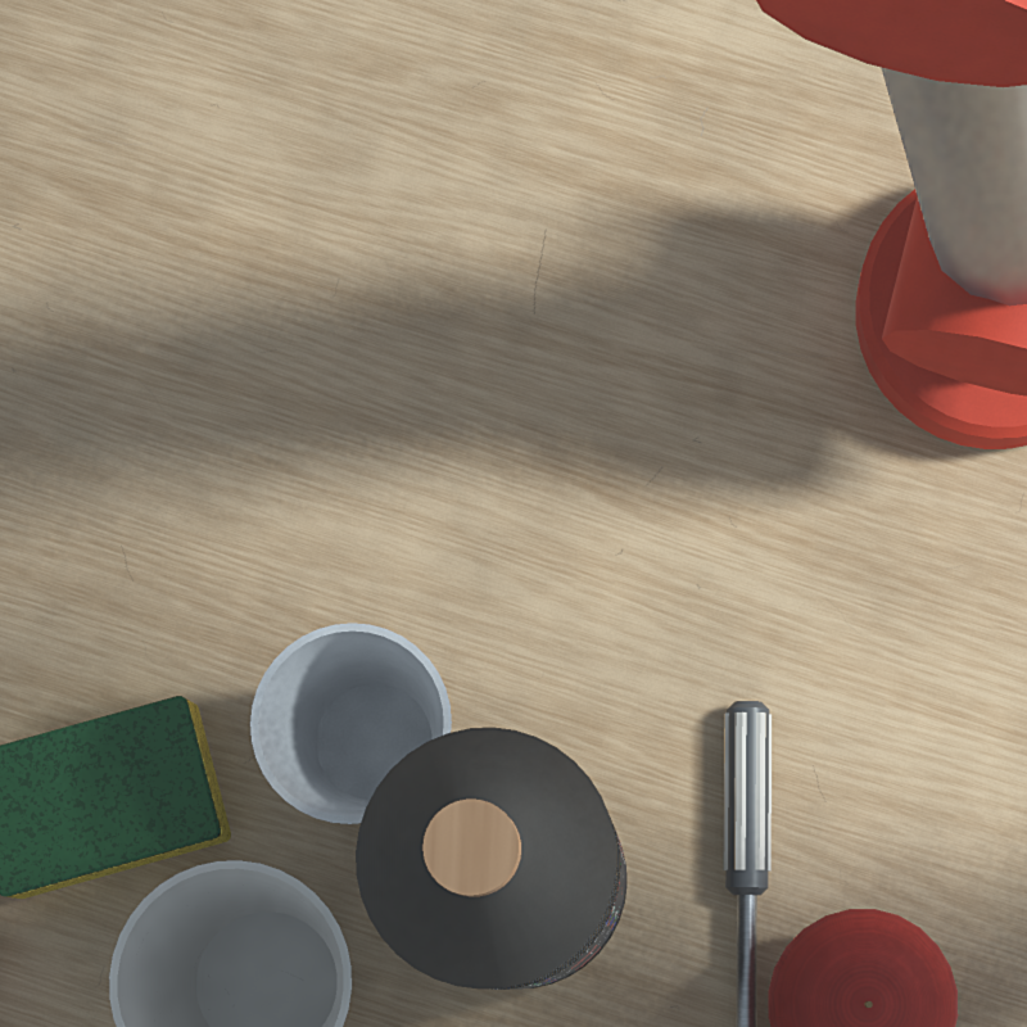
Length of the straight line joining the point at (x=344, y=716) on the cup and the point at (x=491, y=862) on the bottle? 0.325 m
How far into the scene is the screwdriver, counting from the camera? 1.296 m
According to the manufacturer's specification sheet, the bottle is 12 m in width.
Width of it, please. It looks closer to 0.09 m, so I'd double-check that 12 m.
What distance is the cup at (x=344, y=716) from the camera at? 1.316 m
